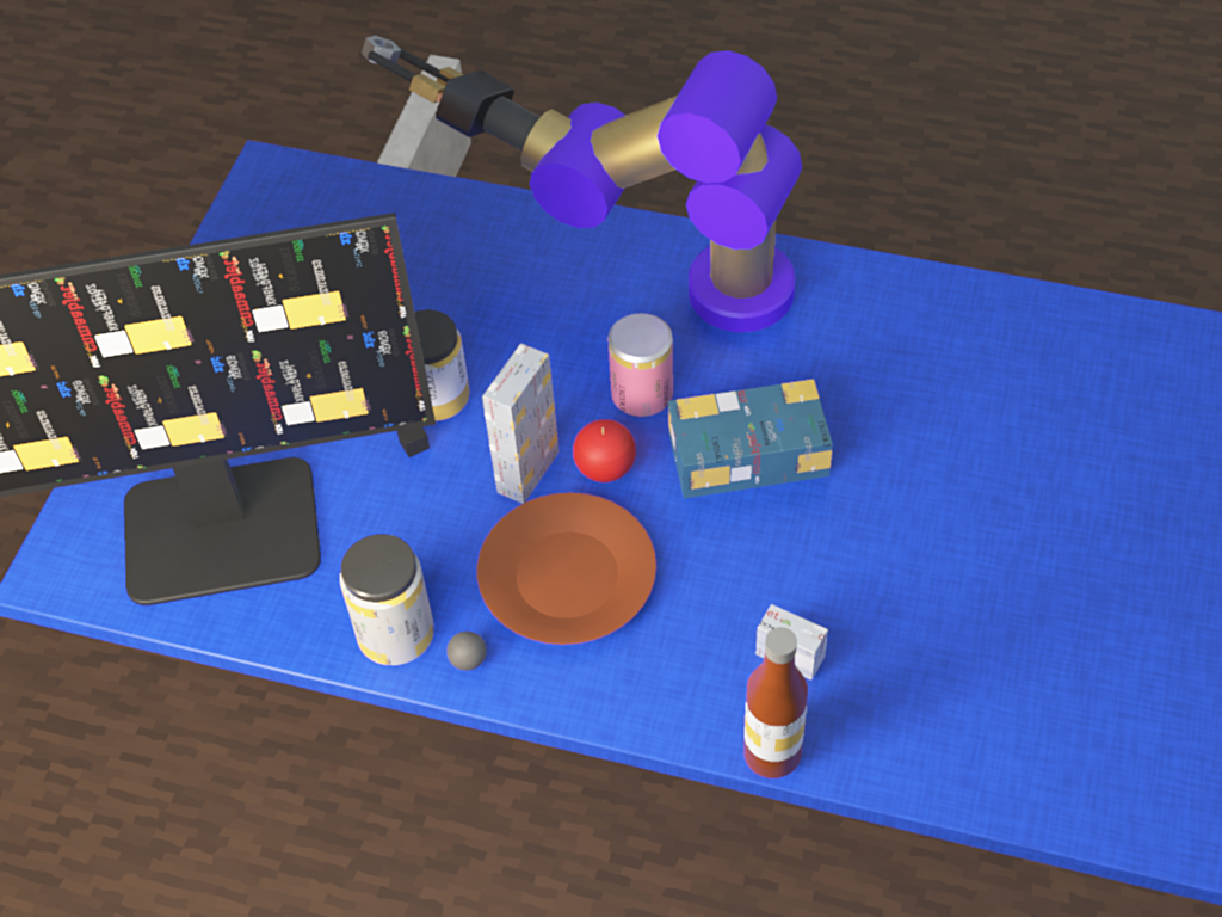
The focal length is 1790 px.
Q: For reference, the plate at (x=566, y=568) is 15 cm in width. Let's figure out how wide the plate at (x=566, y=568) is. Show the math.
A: Actual size ≈ 15.0 cm (from the question)
There's nothing to calculate: the width is 15.0 cm.
